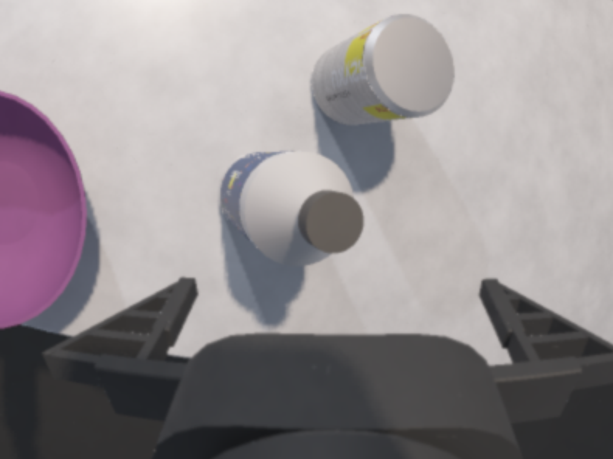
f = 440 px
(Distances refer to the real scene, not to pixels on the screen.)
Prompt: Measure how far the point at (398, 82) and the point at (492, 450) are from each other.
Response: Approximately 24.6 cm

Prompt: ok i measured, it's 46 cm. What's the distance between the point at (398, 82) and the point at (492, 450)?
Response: 46 cm

